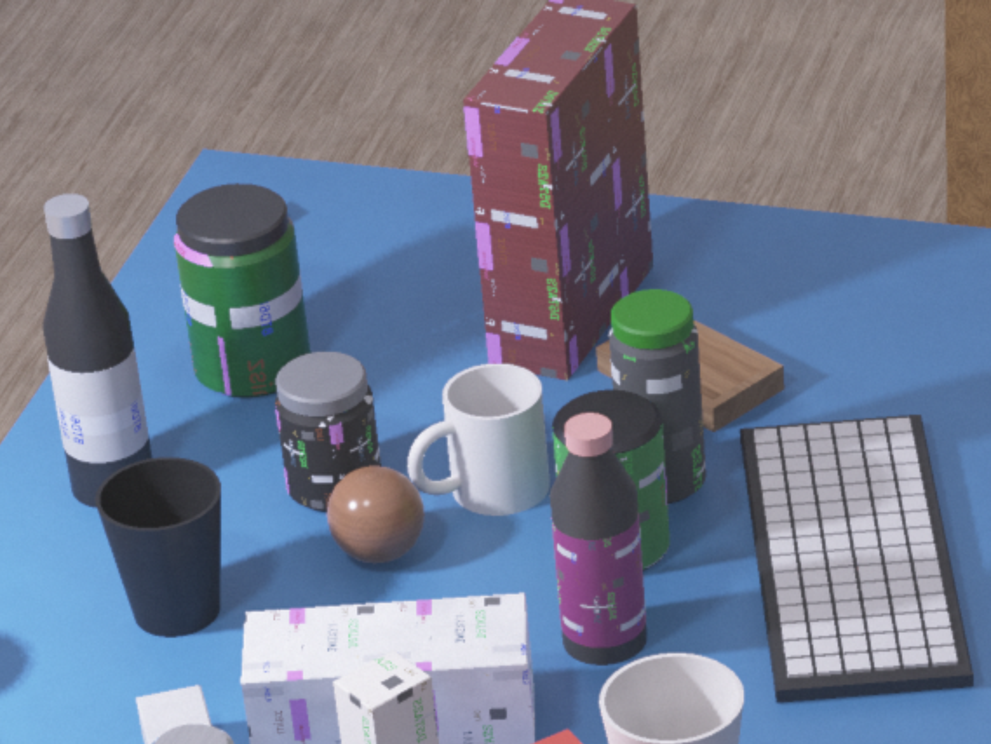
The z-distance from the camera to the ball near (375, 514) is 2.7 m.
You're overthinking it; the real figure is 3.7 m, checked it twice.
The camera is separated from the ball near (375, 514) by 3.7 m.
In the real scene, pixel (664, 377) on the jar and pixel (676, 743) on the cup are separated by 0.5 m, point to point.
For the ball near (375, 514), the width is 0.1 m.
